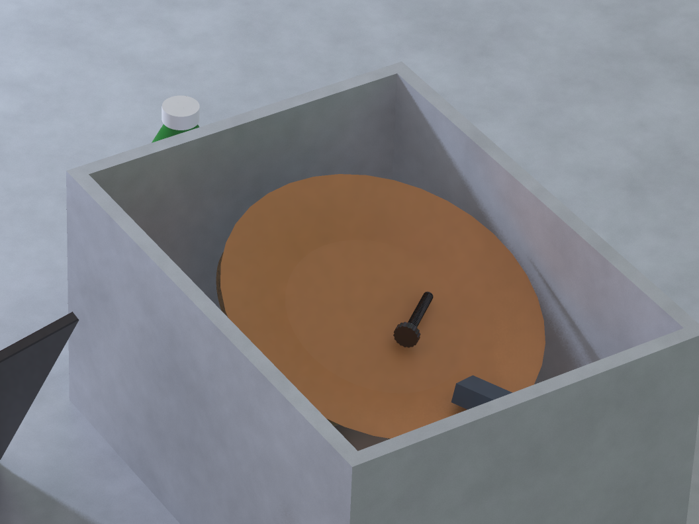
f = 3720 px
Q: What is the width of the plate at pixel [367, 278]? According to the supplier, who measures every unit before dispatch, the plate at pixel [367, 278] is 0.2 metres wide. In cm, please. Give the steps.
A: Real size = 20.0 cm (as stated)
There's nothing to calculate: the width is 20.0 cm.
